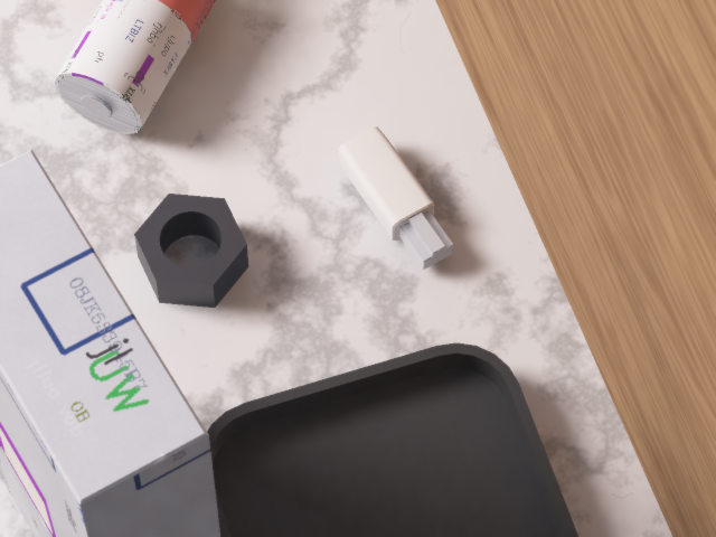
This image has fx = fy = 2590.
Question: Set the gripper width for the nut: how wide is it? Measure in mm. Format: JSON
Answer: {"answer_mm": 36}

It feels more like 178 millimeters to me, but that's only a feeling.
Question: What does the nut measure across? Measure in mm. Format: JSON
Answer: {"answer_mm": 36}

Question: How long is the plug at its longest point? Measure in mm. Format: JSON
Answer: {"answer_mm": 51}

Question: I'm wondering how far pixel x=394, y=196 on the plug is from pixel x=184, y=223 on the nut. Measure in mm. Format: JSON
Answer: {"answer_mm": 70}

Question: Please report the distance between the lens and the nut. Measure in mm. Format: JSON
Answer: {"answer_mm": 854}

